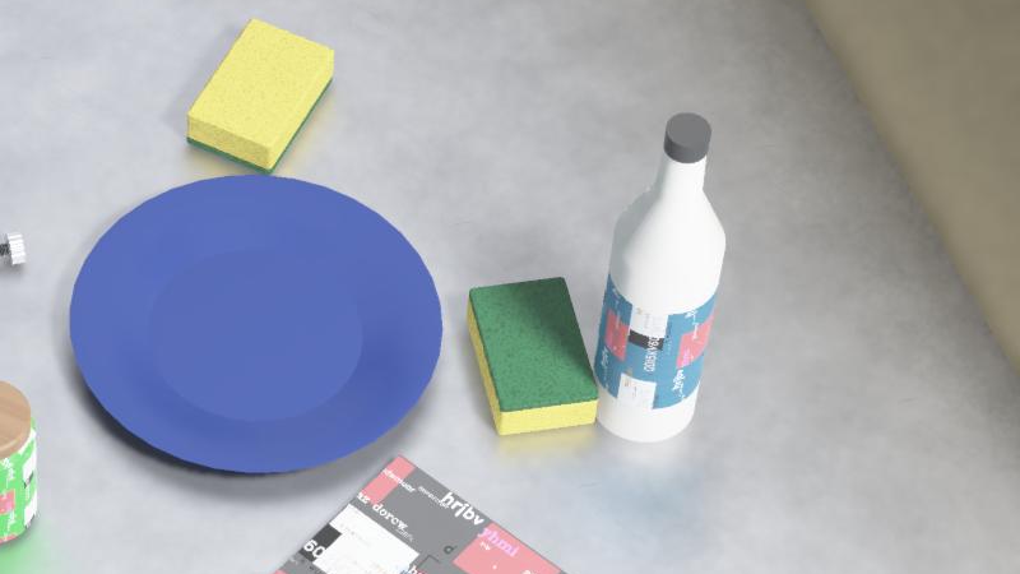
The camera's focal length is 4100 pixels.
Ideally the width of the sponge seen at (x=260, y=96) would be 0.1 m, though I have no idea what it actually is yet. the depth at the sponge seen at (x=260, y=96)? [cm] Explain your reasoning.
Real size ≈ 7.8 cm
Edges: (217, 68), (303, 124)
Apparent size = √((303 - 217)² + (124 - 68)²) = 103 px
Distance from the camera = focal length × real size / apparent size = 4100 × 7.8 / 103 = 310.5 cm
